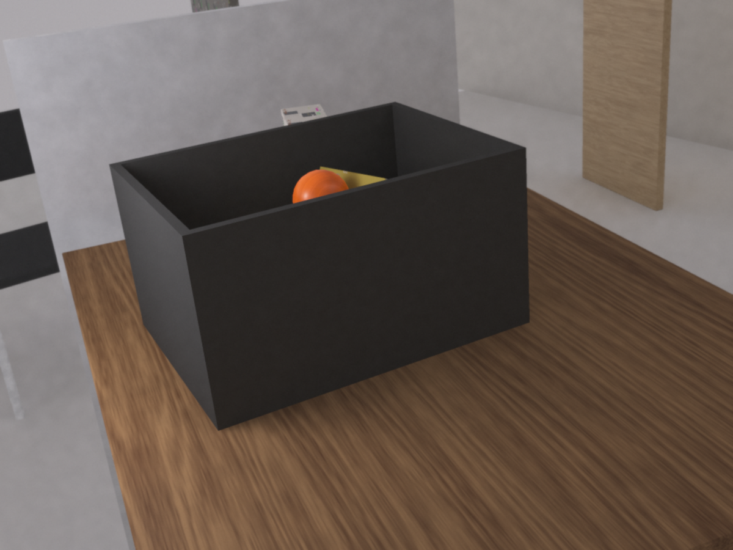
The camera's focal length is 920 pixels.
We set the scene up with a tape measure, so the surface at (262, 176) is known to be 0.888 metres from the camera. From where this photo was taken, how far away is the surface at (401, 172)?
about 0.95 metres
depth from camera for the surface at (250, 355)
about 0.699 metres
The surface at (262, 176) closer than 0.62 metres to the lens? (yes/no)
no
